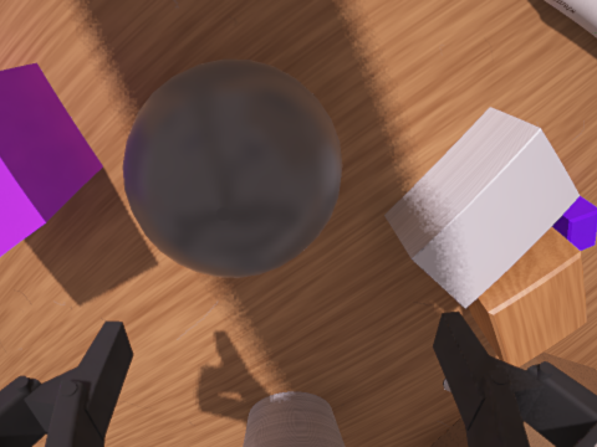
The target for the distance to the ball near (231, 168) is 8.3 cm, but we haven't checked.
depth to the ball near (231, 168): 8.9 cm.
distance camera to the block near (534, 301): 14.2 cm.
